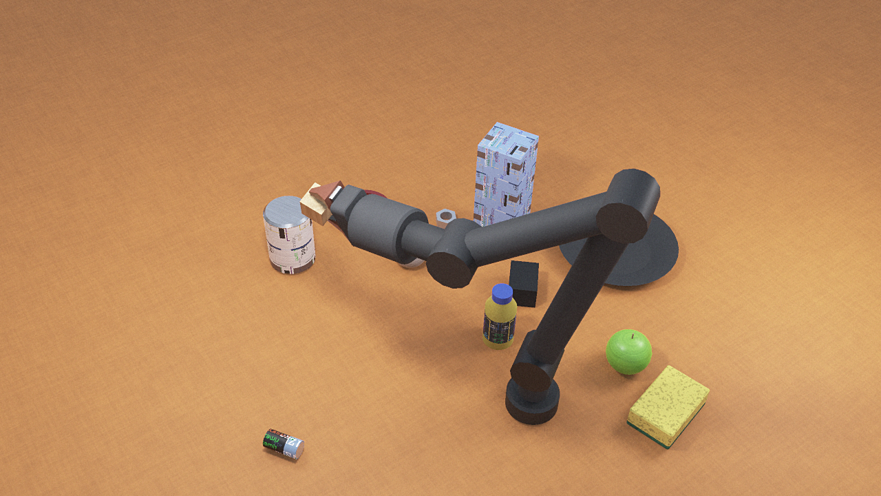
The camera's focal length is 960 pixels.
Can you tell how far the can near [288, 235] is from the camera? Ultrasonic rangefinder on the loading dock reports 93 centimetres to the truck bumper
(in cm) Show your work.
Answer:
Physical size ~ 7.2 cm
Endpoints: (266, 238), (312, 231)
Size in pixels = sqrt((312 - 266)**2 + (238 - 231)**2) = 47 px
Depth = focal length * physical size / size in pixels = 960 * 7.2 / 47 = 147.1 cm
